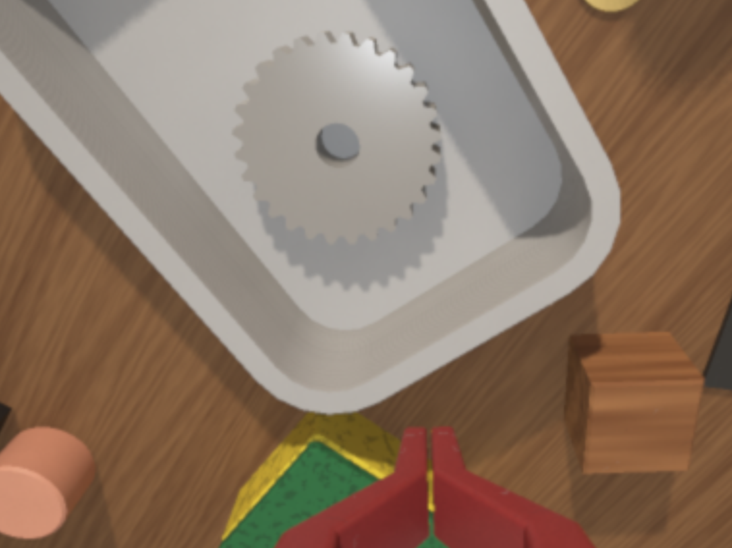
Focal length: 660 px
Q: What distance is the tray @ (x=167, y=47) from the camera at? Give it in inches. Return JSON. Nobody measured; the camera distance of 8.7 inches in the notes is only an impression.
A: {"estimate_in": 7.9}
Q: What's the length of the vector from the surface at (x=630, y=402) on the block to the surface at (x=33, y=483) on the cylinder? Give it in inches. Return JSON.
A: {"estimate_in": 7.9}
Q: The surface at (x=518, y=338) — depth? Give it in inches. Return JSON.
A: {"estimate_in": 9}
